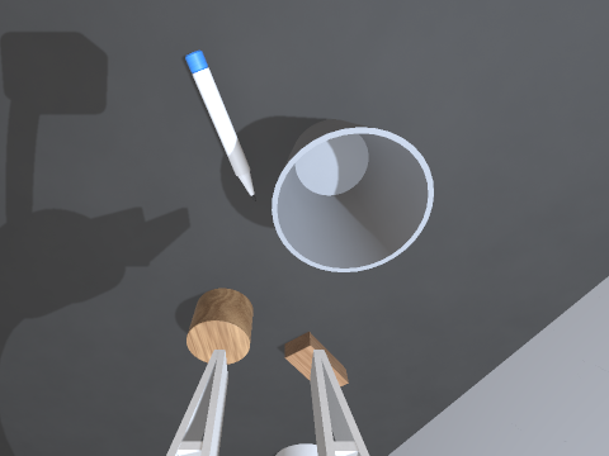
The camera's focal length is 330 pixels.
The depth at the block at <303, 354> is 34 cm.
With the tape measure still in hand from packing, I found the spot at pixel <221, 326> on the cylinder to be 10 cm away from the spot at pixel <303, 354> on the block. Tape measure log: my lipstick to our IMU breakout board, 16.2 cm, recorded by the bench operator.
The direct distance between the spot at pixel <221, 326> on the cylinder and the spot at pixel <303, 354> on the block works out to 10 cm.
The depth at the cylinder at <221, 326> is 27.5 cm.
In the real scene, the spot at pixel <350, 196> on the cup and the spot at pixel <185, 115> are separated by 13.5 cm, point to point.
